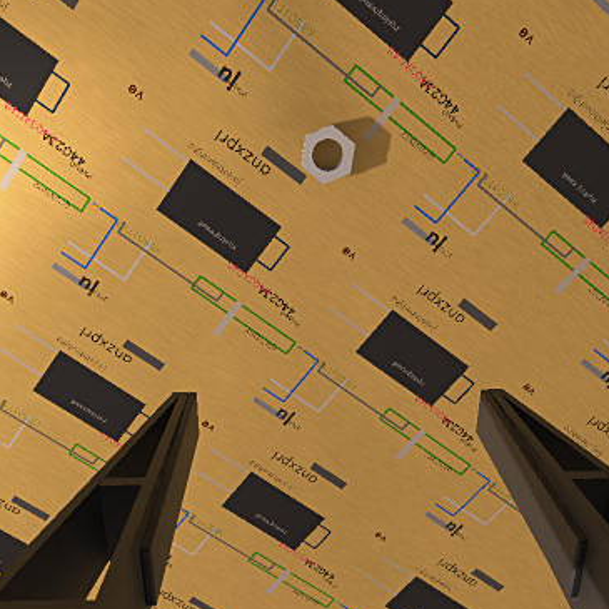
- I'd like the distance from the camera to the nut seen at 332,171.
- 14.8 inches
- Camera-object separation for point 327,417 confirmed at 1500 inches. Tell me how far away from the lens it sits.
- I think there's been a mix-up: it looks like 18 inches, not 1500 inches.
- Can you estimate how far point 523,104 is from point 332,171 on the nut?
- 5.1 inches
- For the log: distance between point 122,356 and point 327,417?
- 6.4 inches
